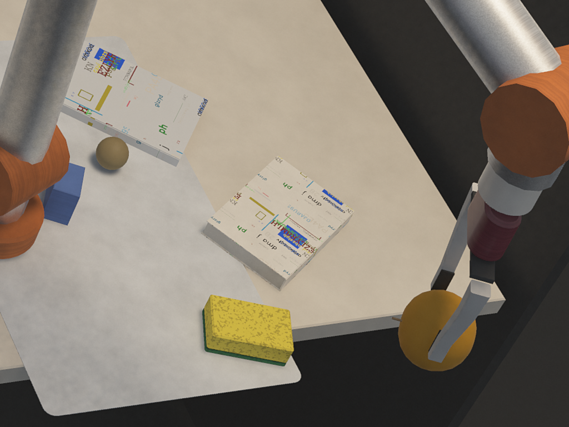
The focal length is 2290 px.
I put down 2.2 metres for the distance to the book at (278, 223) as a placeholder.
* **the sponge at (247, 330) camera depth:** 2.6 metres
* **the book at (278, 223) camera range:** 2.76 metres
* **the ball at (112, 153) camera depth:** 2.72 metres
